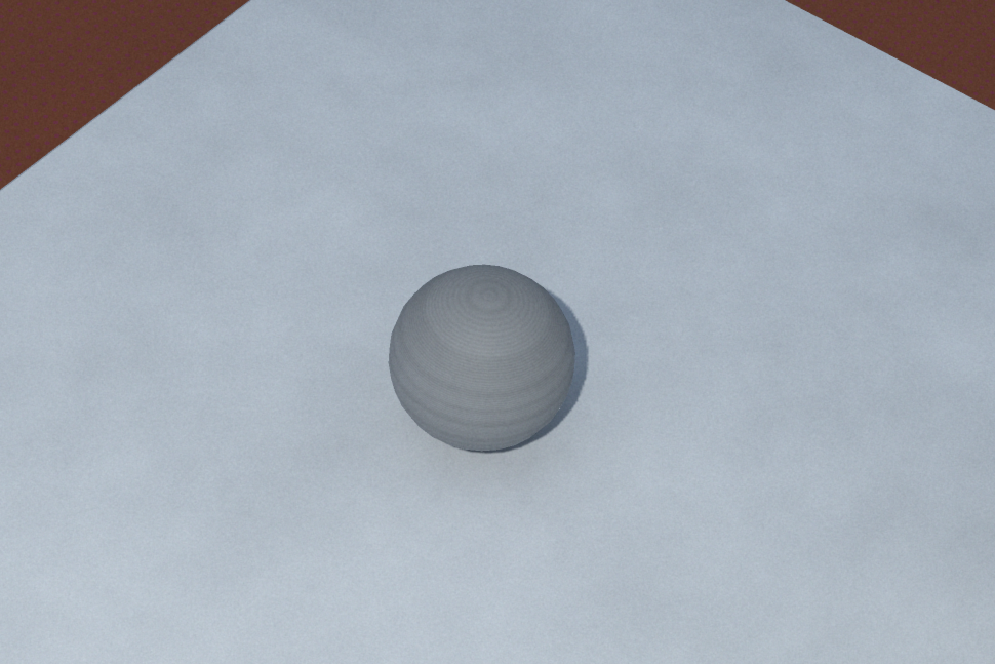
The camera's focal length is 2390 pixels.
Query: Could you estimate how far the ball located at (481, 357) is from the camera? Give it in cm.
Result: approx. 64.3 cm
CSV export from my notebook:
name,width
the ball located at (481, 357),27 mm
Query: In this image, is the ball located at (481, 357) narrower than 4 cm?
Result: yes
